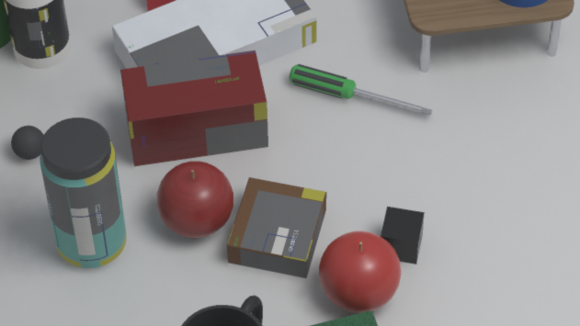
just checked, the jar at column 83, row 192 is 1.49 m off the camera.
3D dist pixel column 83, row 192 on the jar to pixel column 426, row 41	0.39 m.
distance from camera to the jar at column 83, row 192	1.49 m.
